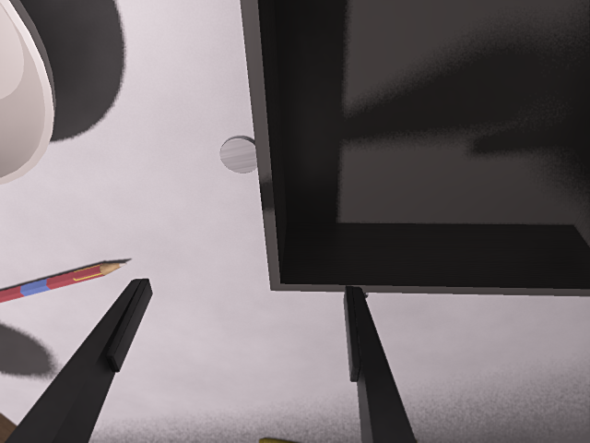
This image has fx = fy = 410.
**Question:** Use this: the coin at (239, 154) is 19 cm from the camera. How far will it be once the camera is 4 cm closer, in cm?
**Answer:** 15 cm.

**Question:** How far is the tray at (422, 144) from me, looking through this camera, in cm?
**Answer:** Approx. 18.1 cm.

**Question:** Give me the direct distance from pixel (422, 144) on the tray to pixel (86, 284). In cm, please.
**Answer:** Approx. 21.6 cm.

